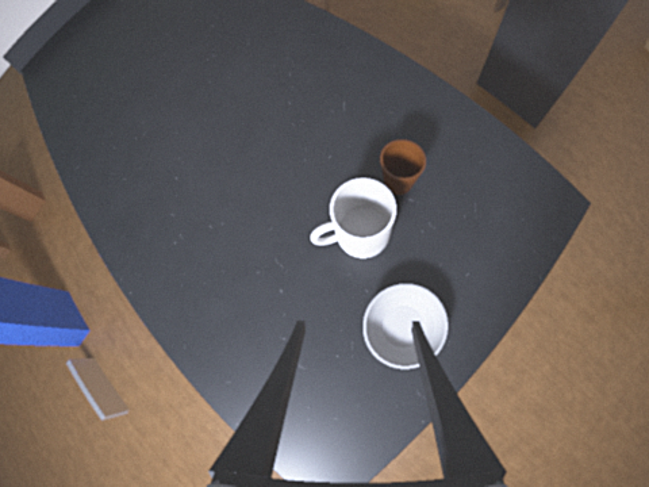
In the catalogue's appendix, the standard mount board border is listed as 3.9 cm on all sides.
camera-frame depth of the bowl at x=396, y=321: 50.9 cm.
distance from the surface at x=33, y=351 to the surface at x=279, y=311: 214.6 cm.
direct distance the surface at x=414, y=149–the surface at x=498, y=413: 131.9 cm.
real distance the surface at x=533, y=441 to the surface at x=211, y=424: 148.1 cm.
